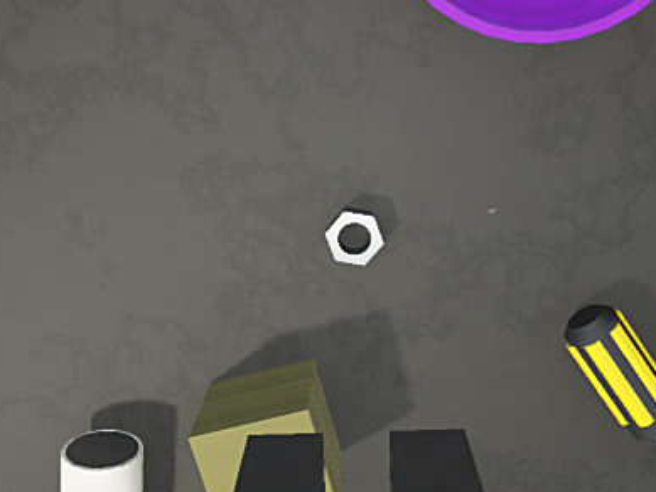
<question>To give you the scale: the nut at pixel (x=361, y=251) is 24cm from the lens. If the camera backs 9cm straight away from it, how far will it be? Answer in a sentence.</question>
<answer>That would be 33cm.</answer>
